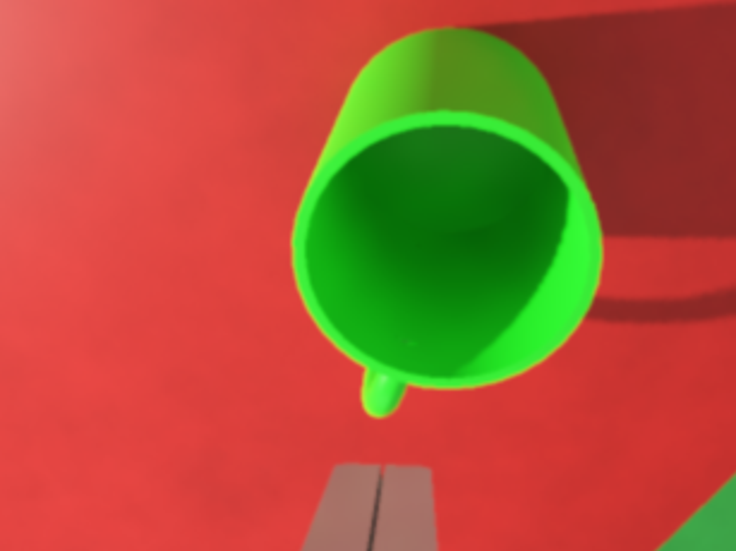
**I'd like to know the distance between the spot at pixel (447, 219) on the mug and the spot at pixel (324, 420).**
~10.8 cm

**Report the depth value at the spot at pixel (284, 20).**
~28.1 cm

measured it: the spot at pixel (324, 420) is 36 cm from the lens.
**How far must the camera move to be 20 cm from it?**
16 cm

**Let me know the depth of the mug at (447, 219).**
~30.7 cm

